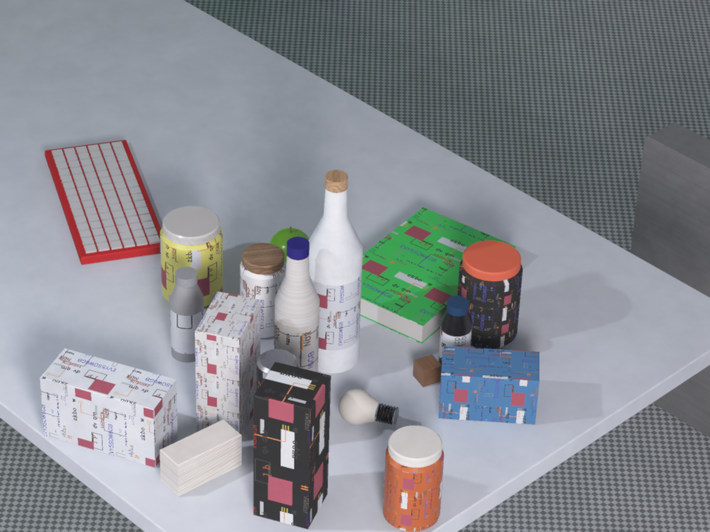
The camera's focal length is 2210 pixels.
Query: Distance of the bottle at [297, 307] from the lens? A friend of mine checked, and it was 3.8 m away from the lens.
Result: 3.8 m
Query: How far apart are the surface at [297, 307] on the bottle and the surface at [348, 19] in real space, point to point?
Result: 3.77 m
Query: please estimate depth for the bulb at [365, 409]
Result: 3.81 m
